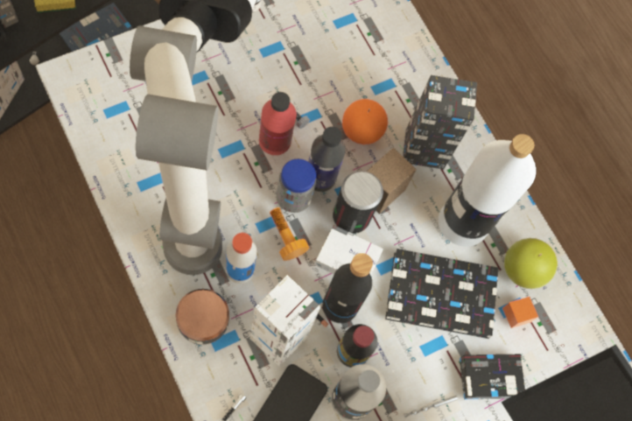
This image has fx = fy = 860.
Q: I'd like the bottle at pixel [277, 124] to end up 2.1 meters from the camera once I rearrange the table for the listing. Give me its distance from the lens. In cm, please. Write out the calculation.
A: Physical span ≈ 5.3 cm
Edges: (261, 121), (293, 125)
Apparent span = √((293 - 261)² + (125 - 121)²) = 32 px
Distance from the camera = focal length × physical span / apparent span = 860 × 5.3 / 32 = 142.4 cm
